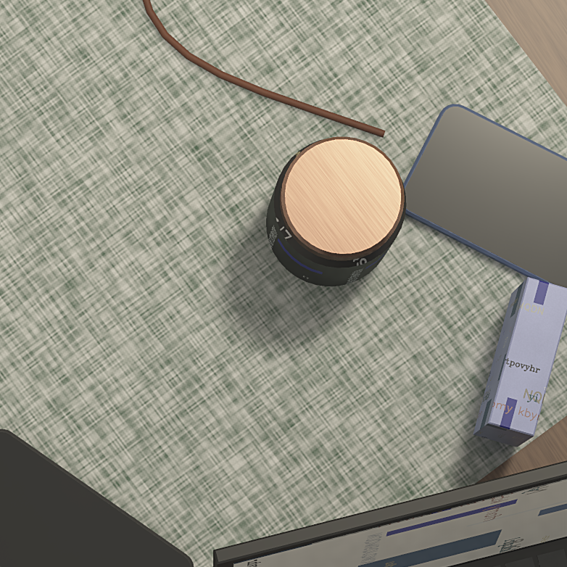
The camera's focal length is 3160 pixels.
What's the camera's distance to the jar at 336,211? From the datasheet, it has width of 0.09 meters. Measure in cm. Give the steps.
True span = 9.0 cm (as stated)
Opposite edges: (277, 182), (393, 240)
Apparent span = sqrt((393 - 277)**2 + (240 - 182)**2) = 130 px
Depth = focal length * true span / apparent span = 3160 * 9.0 / 130 = 218.8 cm
